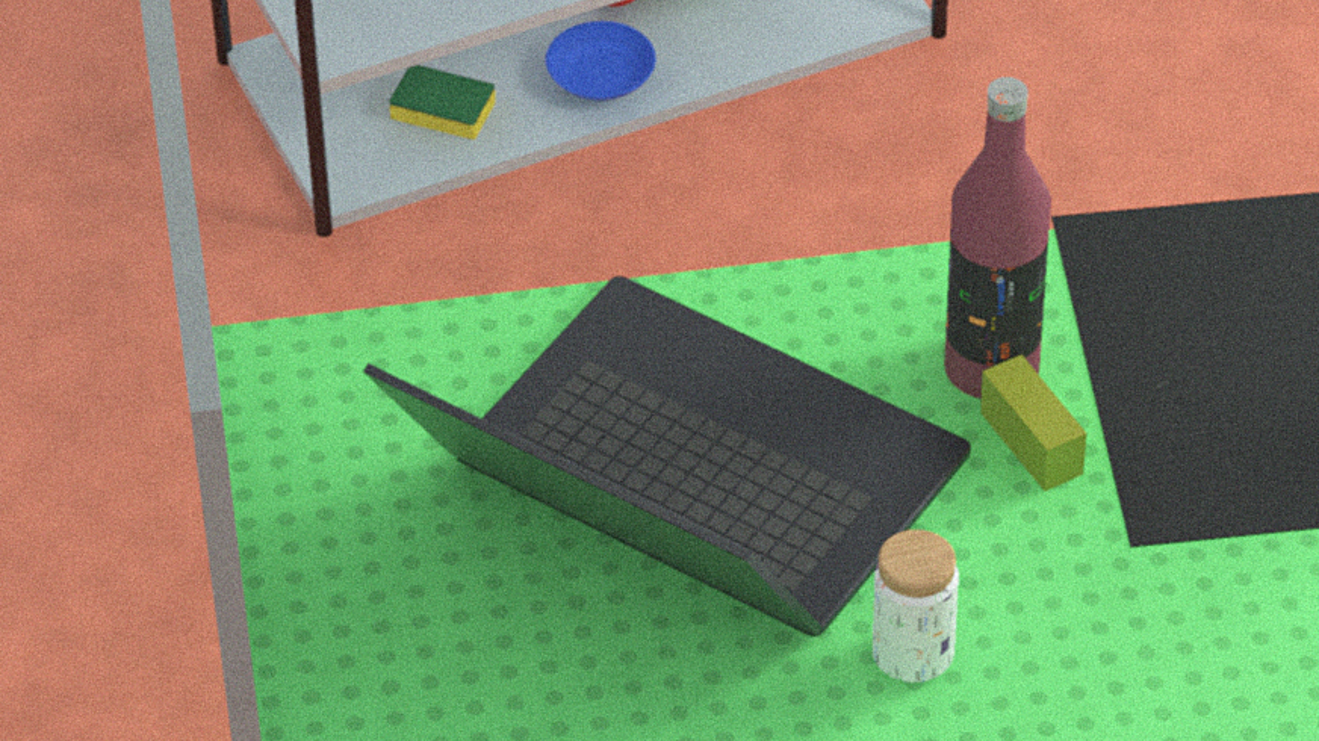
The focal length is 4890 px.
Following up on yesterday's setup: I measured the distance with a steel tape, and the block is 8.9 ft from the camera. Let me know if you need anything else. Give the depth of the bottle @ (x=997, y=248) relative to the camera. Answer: 8.8 ft
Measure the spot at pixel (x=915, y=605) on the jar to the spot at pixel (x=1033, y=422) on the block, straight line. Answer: 0.6 ft
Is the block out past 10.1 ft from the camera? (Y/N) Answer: N
